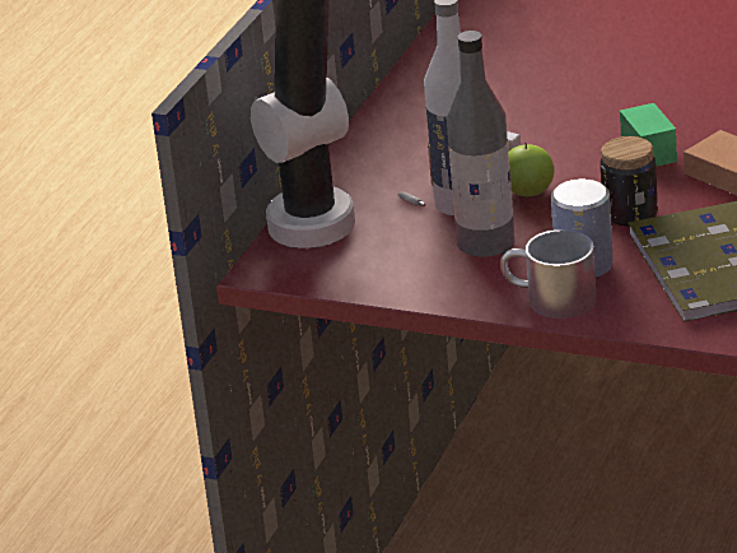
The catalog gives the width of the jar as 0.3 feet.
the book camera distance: 14 feet
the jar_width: 0.3 feet
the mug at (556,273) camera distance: 13.6 feet
